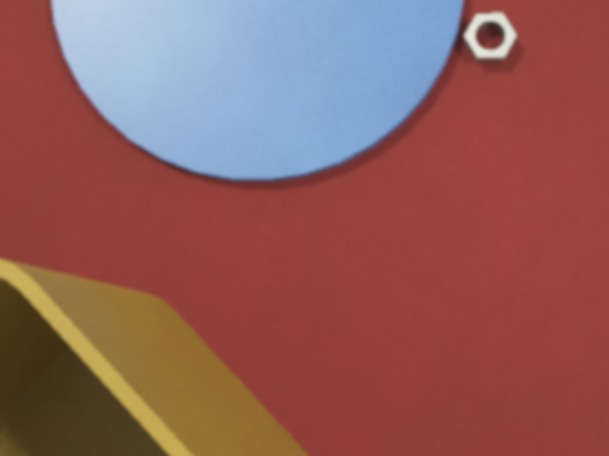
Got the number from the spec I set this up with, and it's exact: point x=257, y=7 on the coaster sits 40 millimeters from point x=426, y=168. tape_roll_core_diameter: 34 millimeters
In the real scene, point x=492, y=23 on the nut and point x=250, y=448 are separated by 84 millimeters, point to point.
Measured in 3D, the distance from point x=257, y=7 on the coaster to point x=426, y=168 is 40 millimeters.
